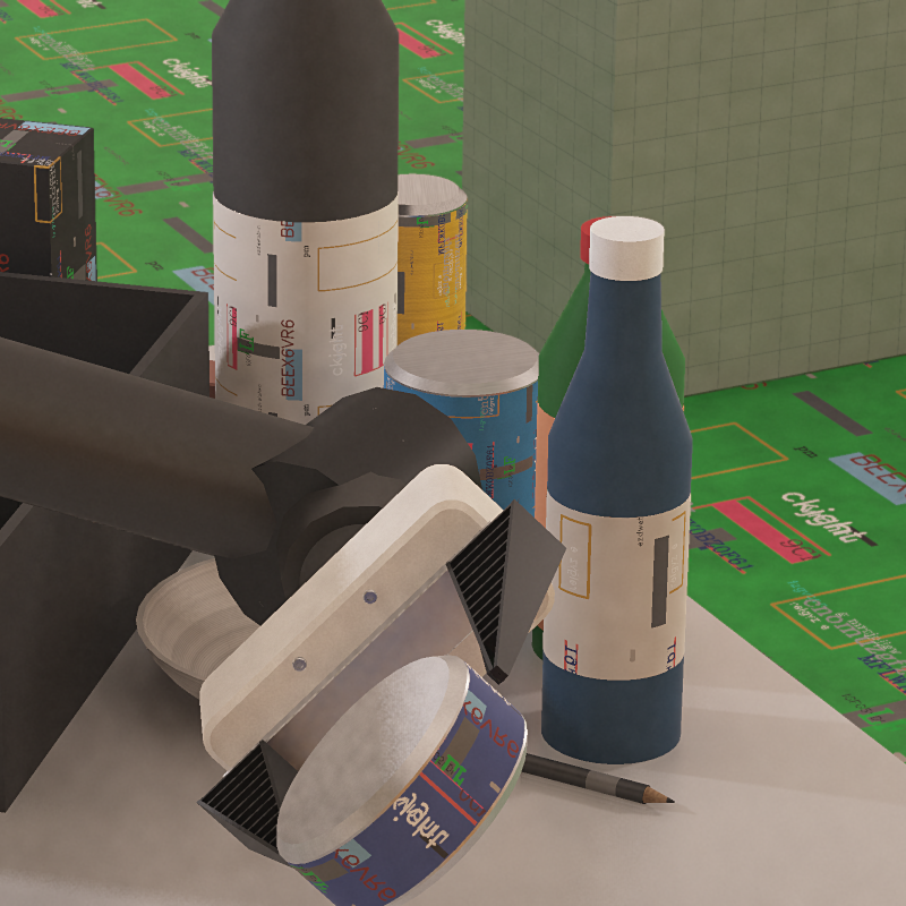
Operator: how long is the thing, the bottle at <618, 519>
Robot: about 0.24 metres
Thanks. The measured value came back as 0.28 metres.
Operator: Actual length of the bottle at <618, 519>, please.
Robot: 0.28 metres
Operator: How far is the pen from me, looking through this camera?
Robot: about 1.99 metres
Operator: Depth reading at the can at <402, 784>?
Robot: about 1.46 metres
